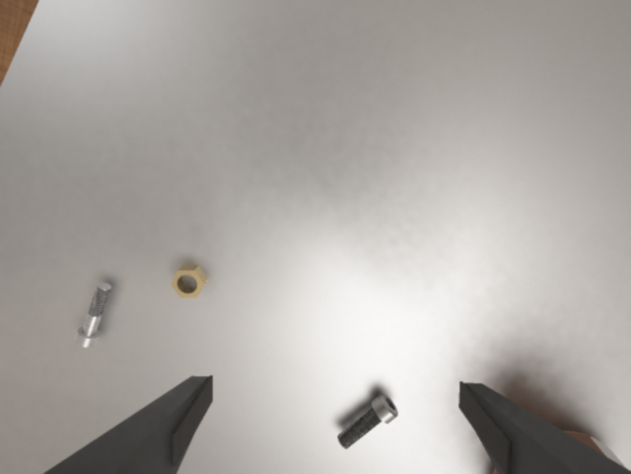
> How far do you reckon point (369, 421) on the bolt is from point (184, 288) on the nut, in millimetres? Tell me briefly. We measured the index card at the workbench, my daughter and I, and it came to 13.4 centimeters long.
From point (369, 421) on the bolt to point (184, 288) on the nut it is 107 millimeters.
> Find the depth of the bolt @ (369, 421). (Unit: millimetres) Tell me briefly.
Seen from the camera, the bolt @ (369, 421) lies at a depth of 199 millimeters.
